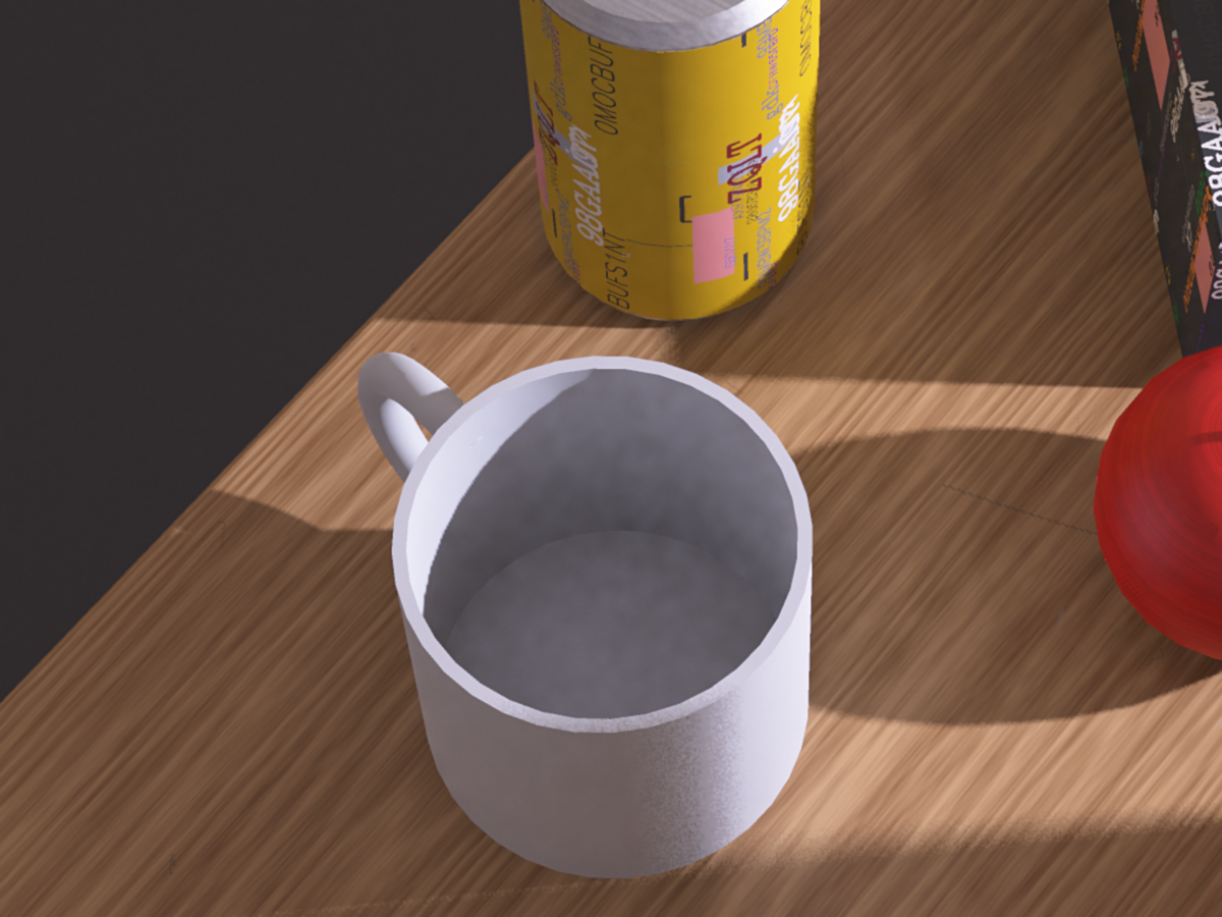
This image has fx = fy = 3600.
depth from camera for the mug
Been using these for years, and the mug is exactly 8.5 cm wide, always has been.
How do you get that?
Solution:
Actual size = 8.5 cm (given)
Edges: (407, 635), (811, 554)
Apparent size = sqrt((811 - 407)**2 + (635 - 554)**2) = 412 px
Distance from the camera = focal length * actual size / apparent size = 3600 * 8.5 / 412 = 74.3 cm
